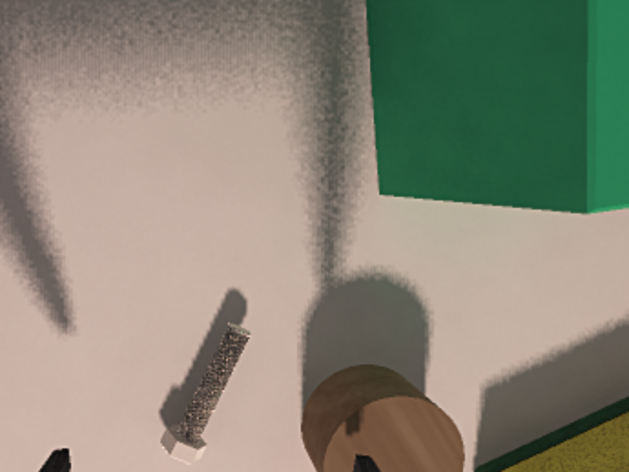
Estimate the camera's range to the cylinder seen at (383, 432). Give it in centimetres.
roughly 16.3 cm
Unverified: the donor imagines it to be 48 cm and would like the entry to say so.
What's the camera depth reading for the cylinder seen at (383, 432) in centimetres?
roughly 16.3 cm
